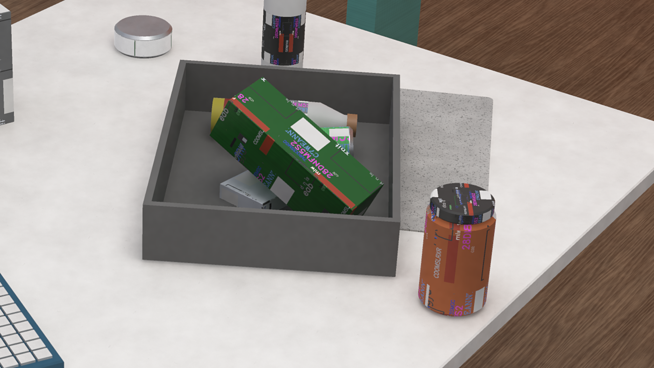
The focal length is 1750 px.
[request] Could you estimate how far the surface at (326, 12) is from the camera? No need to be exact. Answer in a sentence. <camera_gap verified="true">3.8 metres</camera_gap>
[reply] The z-distance from the camera to the surface at (326, 12) is 3.8 metres.
